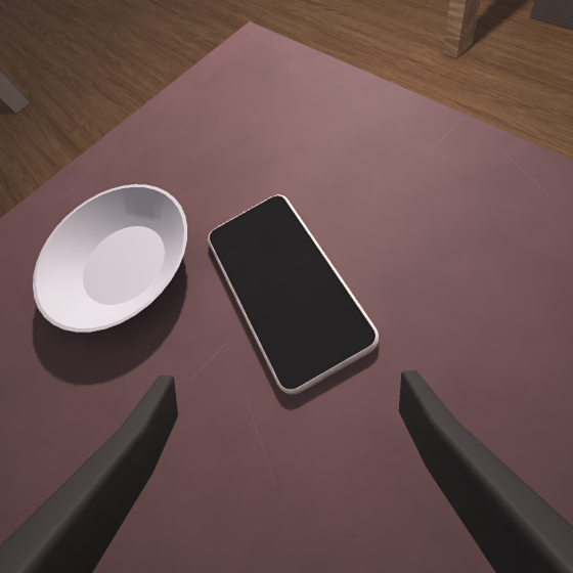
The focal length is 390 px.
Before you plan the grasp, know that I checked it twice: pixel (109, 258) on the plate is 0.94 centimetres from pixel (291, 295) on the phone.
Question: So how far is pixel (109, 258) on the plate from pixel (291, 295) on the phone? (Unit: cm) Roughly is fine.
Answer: 0.94 centimetres can't be right. It looks like about 18 centimetres.

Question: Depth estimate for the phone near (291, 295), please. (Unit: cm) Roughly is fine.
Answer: roughly 29 centimetres

